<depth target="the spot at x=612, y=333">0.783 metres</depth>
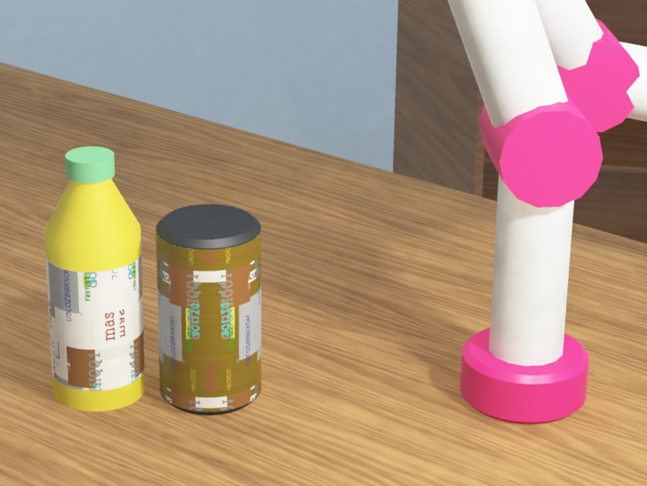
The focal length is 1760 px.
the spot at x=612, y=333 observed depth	0.783 metres
